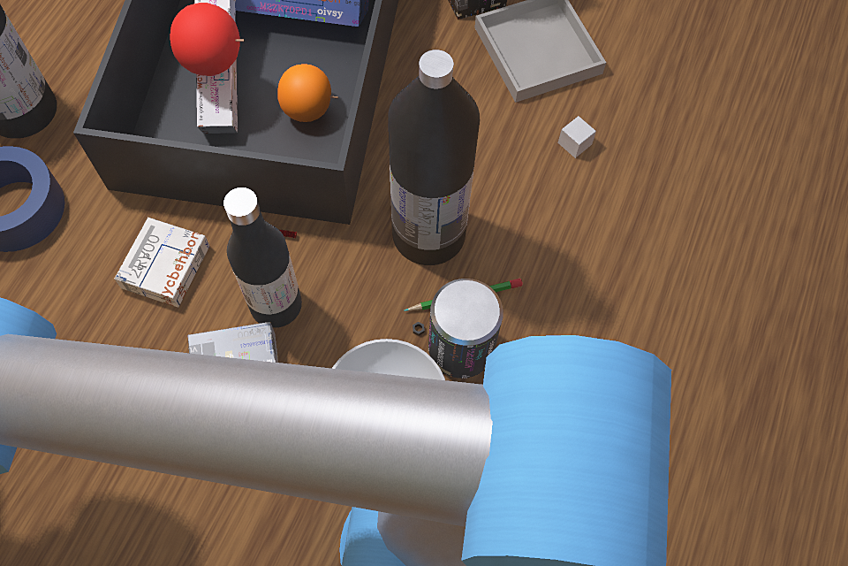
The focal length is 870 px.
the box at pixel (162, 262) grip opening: 80 mm.
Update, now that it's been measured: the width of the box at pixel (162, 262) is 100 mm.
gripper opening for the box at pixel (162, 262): 100 mm.
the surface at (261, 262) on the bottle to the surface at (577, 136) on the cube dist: 551 mm.
